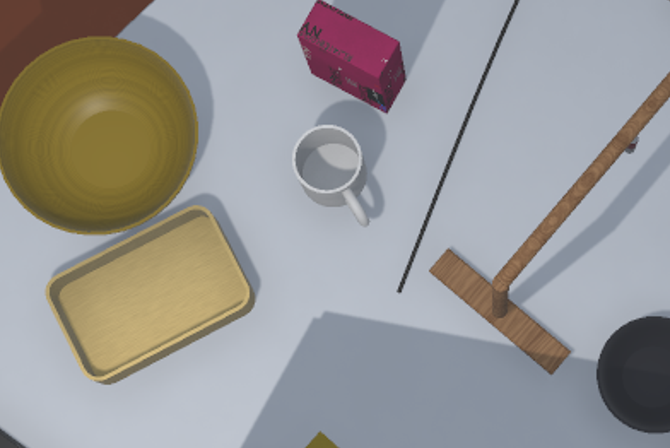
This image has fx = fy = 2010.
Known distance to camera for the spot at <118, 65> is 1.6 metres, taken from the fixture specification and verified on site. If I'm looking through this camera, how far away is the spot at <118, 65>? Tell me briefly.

From what you told me, 1.6 metres.

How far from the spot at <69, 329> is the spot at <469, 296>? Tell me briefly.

Straight line: 0.31 metres.

